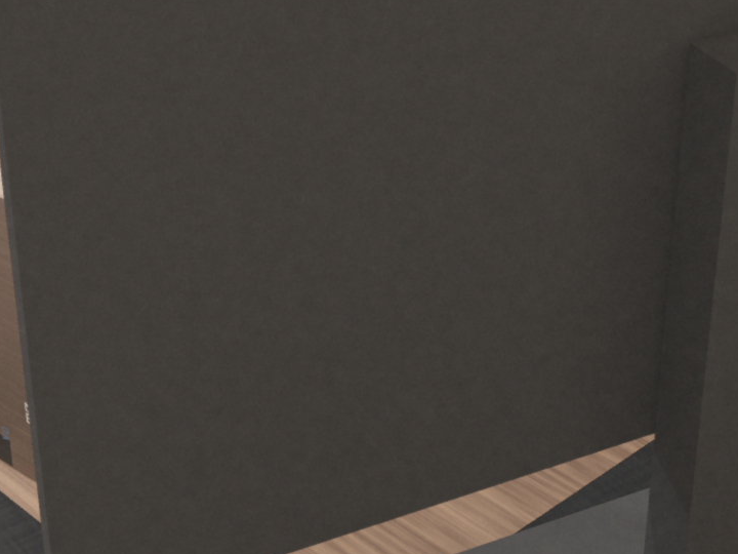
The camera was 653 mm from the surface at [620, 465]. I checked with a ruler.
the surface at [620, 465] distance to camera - 653 mm
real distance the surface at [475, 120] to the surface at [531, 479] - 234 mm
